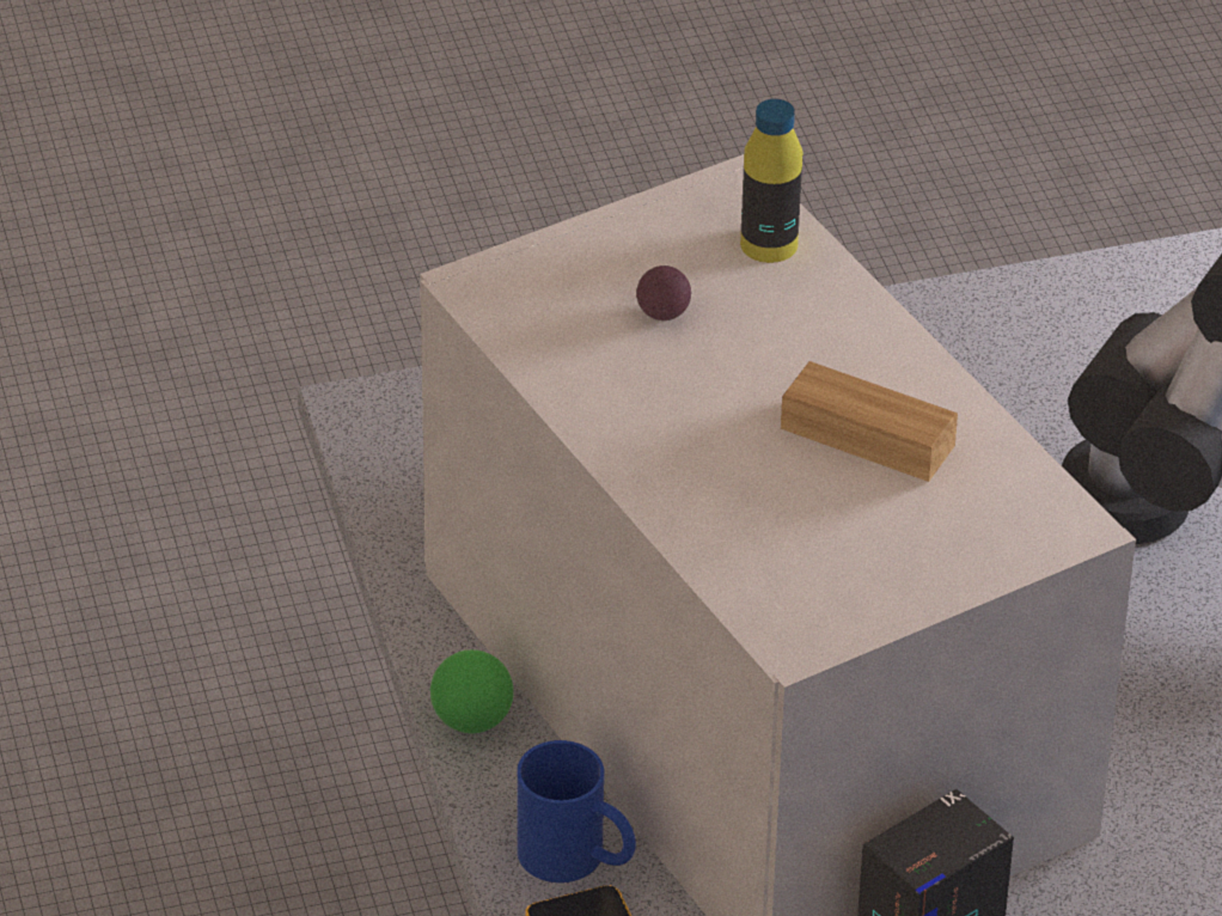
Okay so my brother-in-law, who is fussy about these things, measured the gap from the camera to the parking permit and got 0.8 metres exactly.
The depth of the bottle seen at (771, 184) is 3.6 metres.
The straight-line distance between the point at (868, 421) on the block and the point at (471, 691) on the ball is 0.4 metres.
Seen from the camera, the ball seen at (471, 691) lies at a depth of 3.7 metres.
